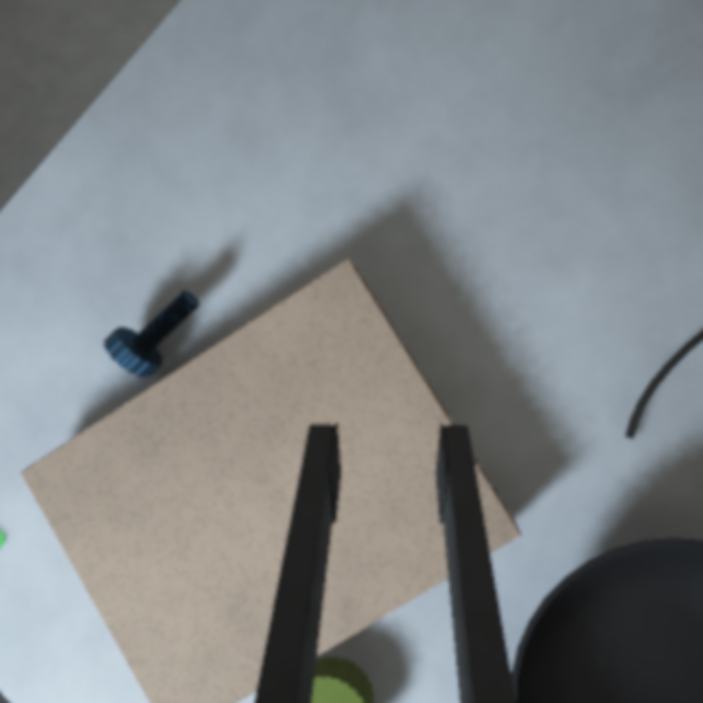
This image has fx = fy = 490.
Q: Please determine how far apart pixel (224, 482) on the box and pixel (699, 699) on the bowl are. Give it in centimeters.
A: The distance from pixel (224, 482) on the box to pixel (699, 699) on the bowl is 26 cm.
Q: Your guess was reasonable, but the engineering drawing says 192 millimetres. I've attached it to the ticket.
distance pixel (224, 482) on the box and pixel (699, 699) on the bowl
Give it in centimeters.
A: The distance from pixel (224, 482) on the box to pixel (699, 699) on the bowl is 19.2 cm.
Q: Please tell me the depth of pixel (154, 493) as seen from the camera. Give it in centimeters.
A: Relative to the camera, pixel (154, 493) sits at a depth of 18.9 cm.
